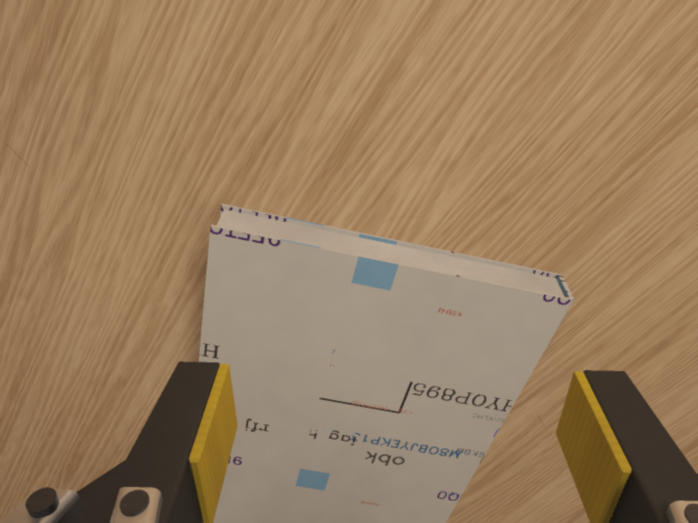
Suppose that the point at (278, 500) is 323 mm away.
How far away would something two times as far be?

646 mm

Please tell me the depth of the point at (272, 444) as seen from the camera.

Roughly 294 mm

